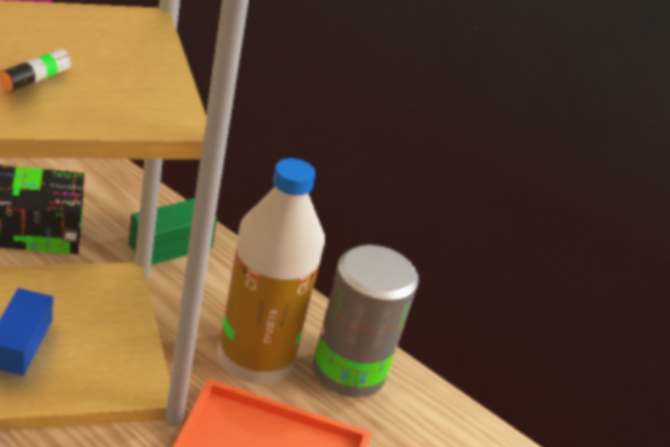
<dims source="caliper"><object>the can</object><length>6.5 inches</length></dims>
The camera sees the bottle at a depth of 40.2 inches.
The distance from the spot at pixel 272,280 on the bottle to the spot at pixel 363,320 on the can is 4 inches.
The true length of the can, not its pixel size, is 6.5 inches.
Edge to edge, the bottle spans 3.2 inches.
